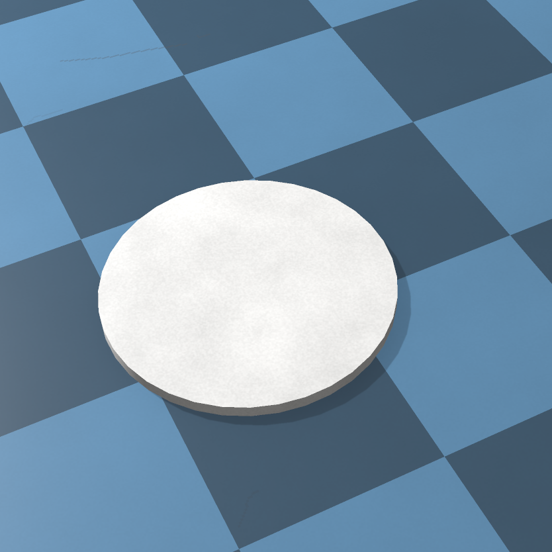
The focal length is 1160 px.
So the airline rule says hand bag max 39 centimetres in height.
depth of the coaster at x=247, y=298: 33.6 centimetres
